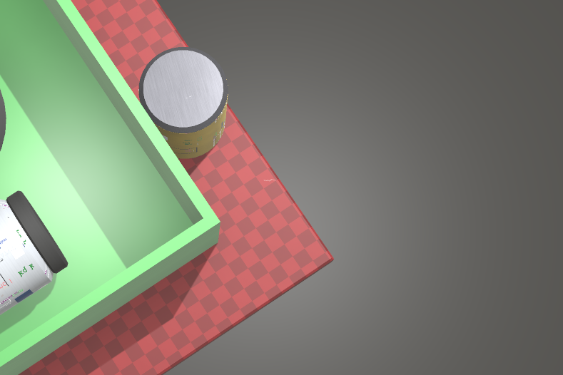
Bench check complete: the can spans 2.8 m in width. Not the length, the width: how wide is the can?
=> It looks closer to 2.8 inches, so I'd double-check that 2.8 m.
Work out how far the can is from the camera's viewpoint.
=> 38.1 inches
